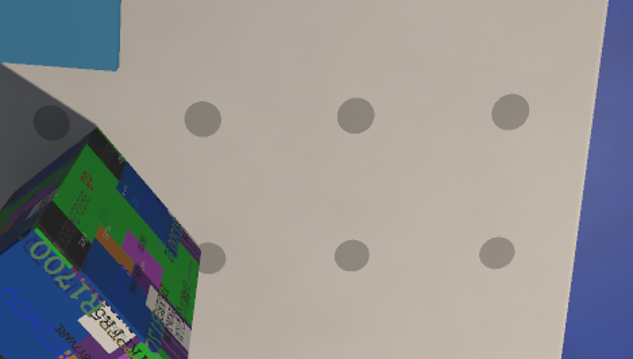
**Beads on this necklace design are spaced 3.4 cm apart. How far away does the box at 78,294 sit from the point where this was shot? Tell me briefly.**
About 21.6 cm.

